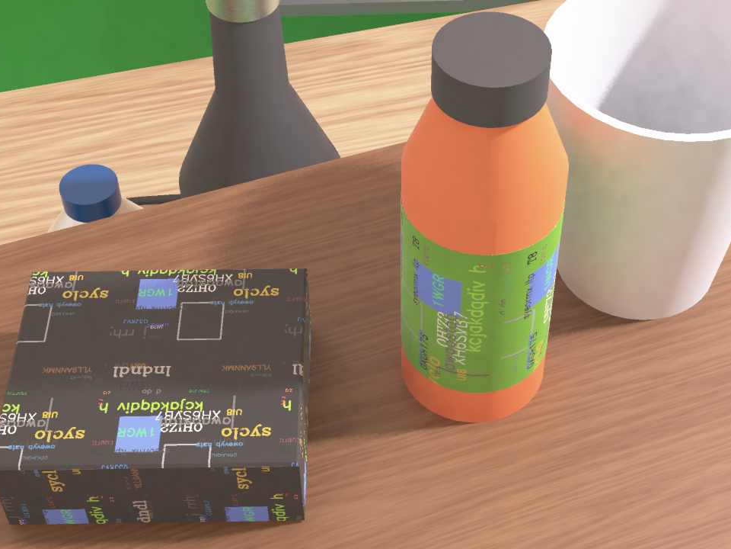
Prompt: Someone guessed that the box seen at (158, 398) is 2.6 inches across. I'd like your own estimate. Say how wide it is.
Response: 3.4 inches

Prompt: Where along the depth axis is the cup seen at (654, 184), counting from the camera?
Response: 15.3 inches

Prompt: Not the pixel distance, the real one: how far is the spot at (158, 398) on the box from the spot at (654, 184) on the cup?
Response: 6.1 inches

